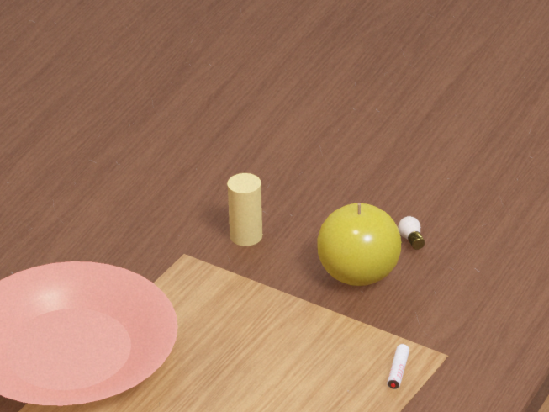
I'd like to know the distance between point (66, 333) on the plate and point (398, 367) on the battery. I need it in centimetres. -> 28 cm
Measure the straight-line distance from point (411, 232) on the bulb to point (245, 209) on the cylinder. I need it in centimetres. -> 14 cm
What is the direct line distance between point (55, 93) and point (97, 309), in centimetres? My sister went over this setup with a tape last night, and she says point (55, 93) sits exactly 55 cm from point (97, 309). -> 55 cm
